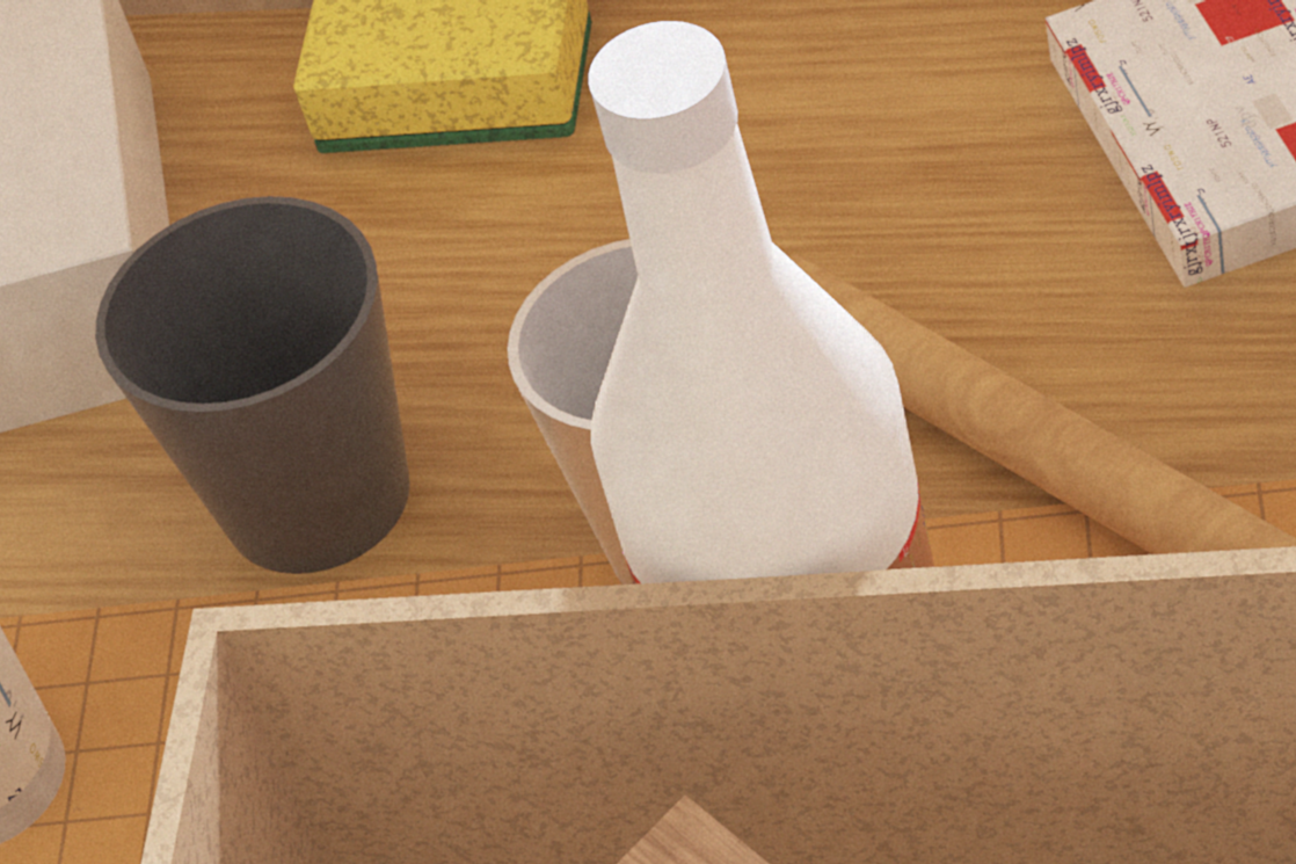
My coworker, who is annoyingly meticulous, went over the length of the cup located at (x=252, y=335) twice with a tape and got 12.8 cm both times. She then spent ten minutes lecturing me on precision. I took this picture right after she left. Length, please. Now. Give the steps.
Physical size ≈ 12.8 cm (given)
So the length is 12.8 cm.
